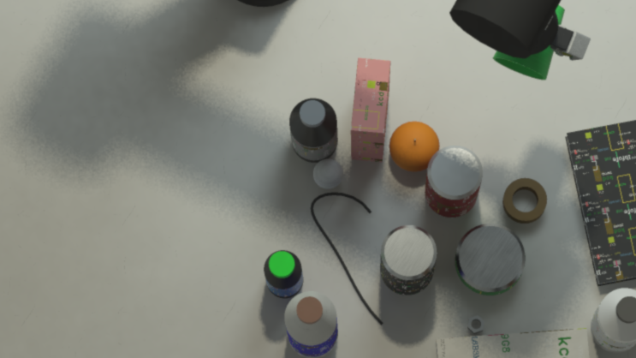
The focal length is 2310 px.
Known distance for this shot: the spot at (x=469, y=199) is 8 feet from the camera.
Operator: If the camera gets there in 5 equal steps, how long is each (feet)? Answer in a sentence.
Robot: That comes to 1.6 feet.
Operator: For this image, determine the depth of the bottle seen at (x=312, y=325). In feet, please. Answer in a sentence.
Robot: The depth is 7.7 feet.
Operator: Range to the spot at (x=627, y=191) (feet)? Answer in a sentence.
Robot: It's 8.2 feet away.
